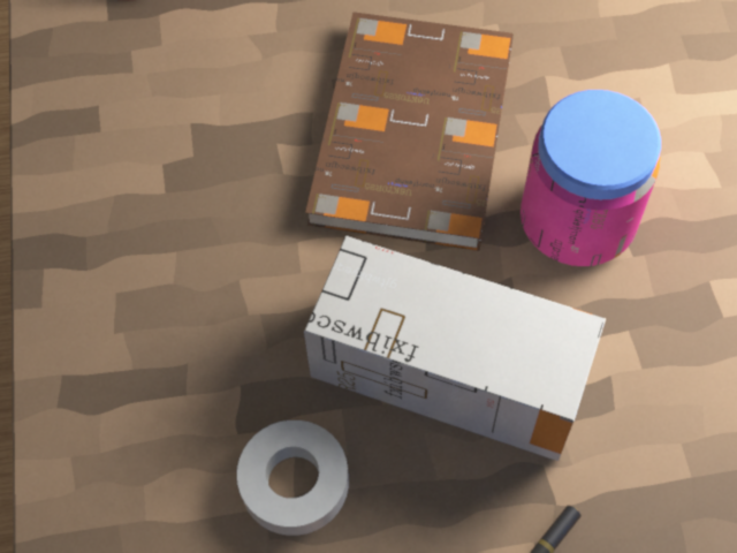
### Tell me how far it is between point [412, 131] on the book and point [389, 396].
Somewhere around 19.3 centimeters.

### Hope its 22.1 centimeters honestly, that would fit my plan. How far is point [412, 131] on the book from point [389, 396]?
The distance is about 19.3 centimeters.

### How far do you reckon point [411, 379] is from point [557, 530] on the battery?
Estimated: 12.2 centimeters.

